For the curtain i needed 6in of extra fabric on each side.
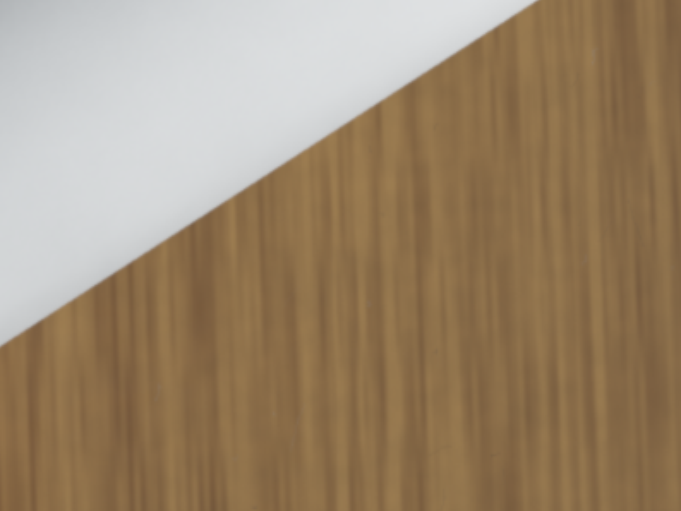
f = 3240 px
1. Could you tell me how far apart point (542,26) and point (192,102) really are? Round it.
around 19in
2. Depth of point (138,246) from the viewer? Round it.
around 20in
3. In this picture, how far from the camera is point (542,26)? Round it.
around 38in
